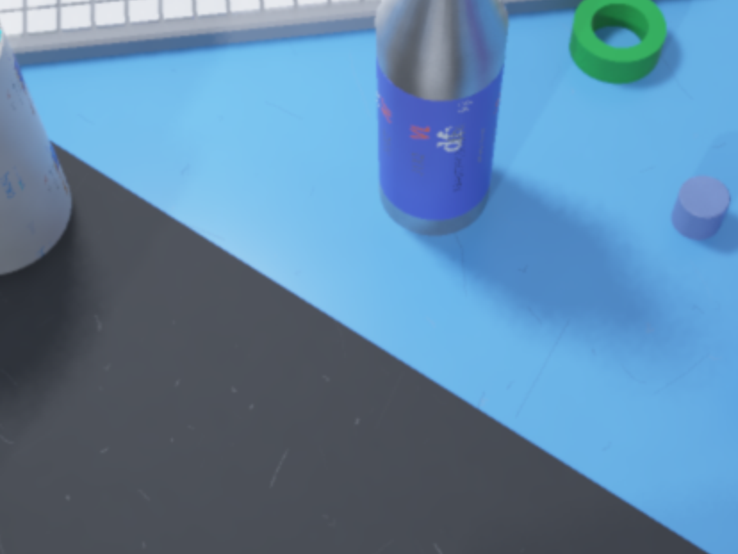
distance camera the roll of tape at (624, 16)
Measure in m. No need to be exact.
0.7 m
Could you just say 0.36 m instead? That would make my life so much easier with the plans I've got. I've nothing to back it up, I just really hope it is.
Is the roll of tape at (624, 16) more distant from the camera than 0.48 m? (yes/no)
yes
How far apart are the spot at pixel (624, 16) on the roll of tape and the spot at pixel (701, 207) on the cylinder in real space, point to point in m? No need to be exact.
0.14 m
